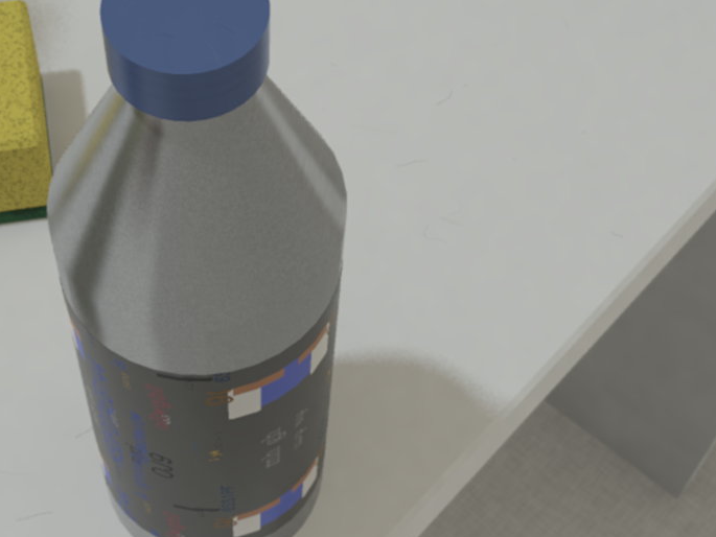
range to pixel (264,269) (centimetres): 28
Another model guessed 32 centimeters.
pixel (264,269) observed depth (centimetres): 28
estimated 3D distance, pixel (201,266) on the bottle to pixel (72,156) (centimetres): 4
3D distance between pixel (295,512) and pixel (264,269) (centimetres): 13
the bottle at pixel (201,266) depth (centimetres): 28
